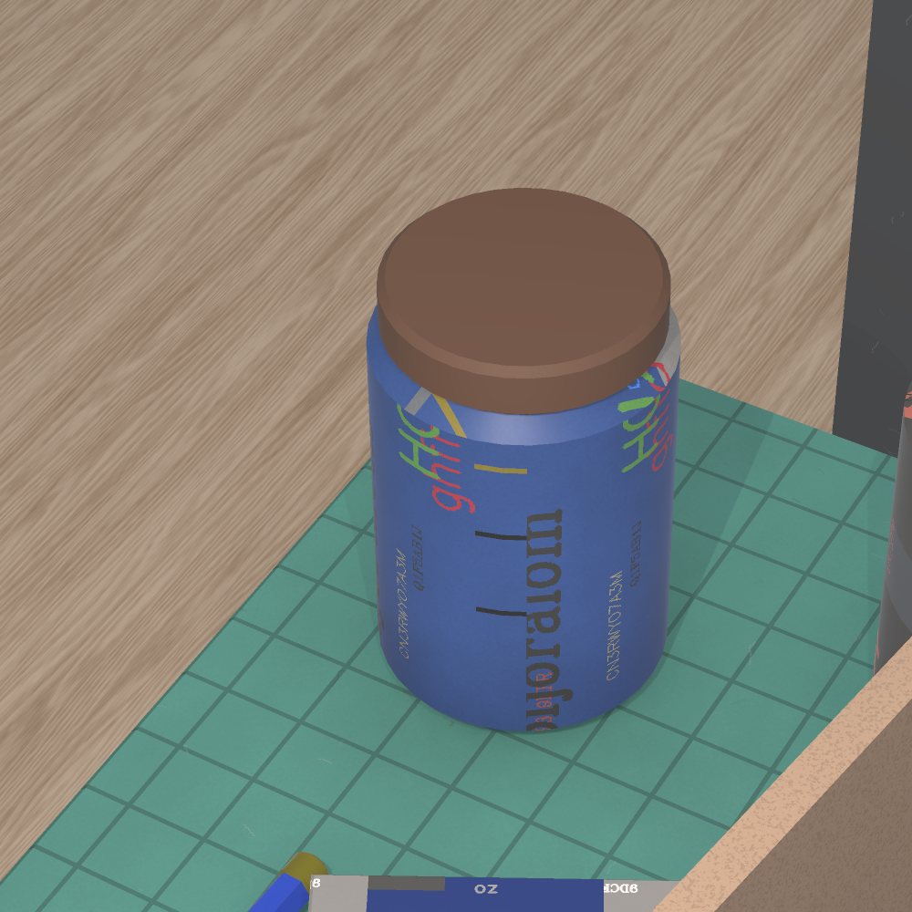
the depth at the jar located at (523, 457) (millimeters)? Approx. 725mm.
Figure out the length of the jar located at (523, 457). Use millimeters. Approx. 138mm.
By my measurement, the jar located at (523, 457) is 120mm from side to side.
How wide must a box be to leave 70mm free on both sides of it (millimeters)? 260mm.
